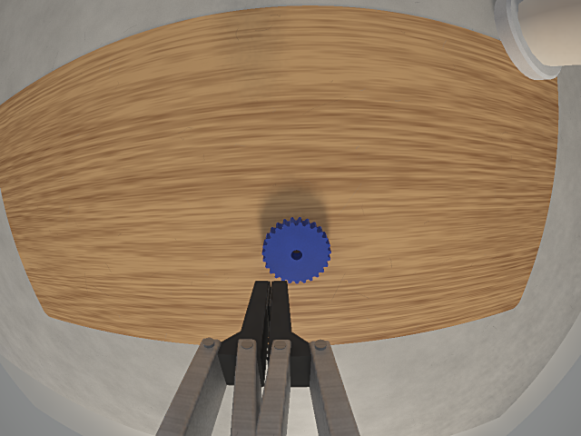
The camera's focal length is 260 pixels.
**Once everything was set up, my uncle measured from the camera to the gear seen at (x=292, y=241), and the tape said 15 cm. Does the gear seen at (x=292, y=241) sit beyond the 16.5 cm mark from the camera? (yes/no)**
no

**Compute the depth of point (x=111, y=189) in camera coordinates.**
The camera is 14.8 cm from point (x=111, y=189).

